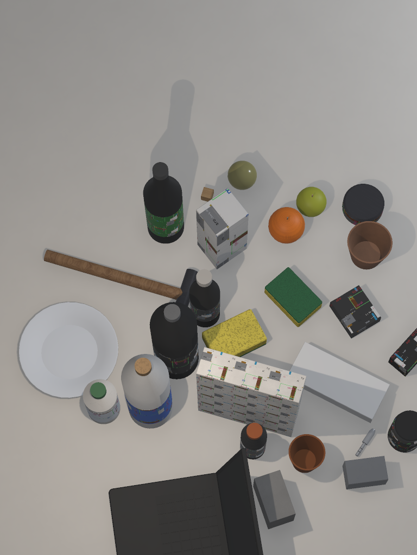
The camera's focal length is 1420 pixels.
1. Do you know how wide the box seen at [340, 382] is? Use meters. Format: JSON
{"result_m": 0.08}
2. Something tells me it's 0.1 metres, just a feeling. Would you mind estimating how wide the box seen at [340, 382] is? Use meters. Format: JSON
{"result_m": 0.08}
